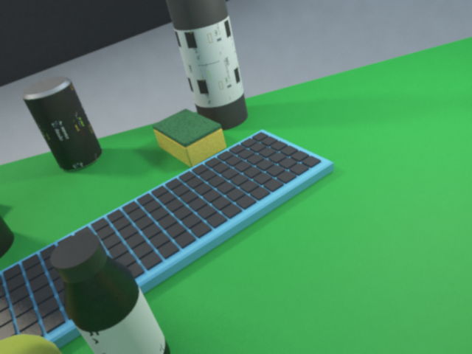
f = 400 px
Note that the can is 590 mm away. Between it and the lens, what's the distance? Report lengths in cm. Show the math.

Distance from the camera ~ 59.0 cm, as given
There's nothing to calculate: the depth is 59.0 cm.
